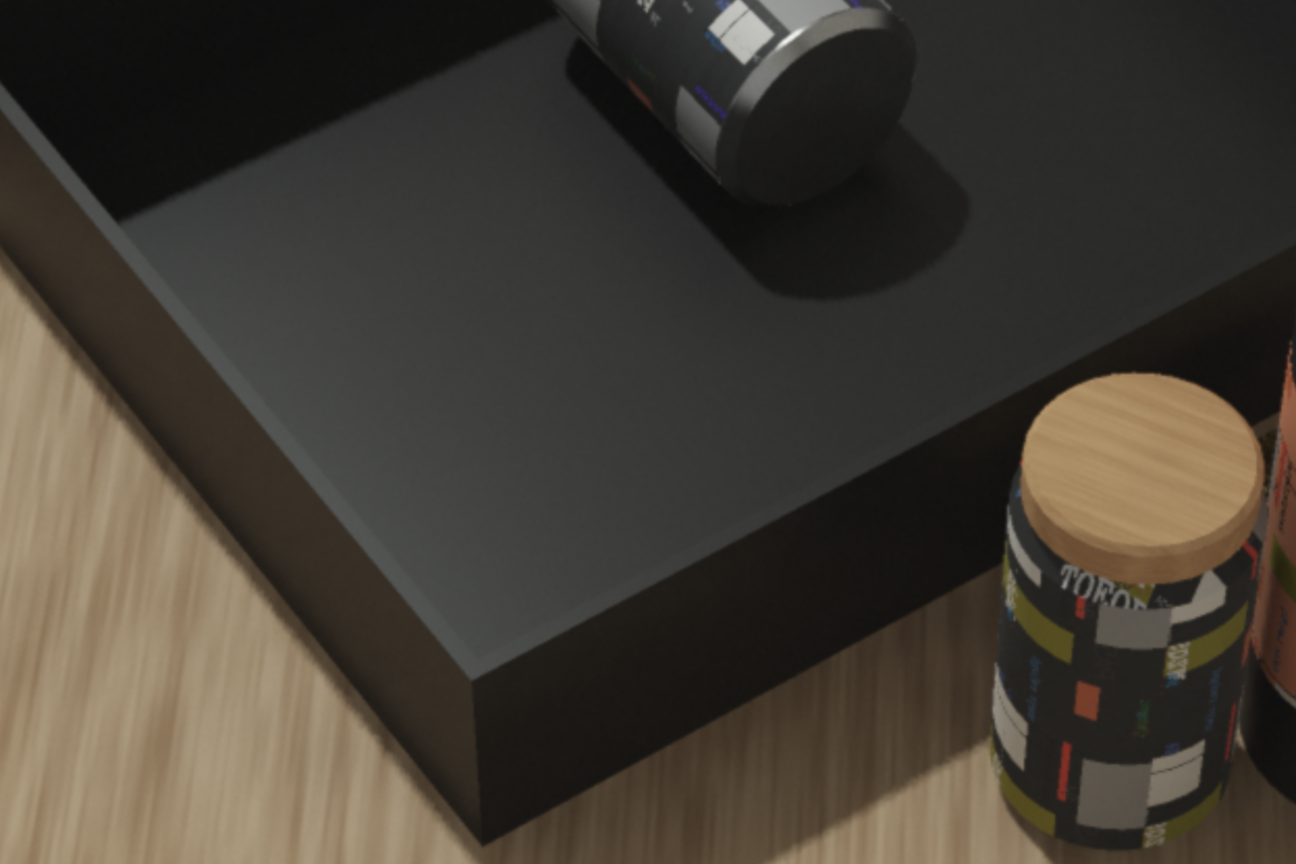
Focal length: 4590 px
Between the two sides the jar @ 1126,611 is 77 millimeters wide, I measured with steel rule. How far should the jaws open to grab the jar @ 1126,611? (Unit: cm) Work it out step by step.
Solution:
Physical span = 7.7 cm (your figure)
Answer: 7.7 cm
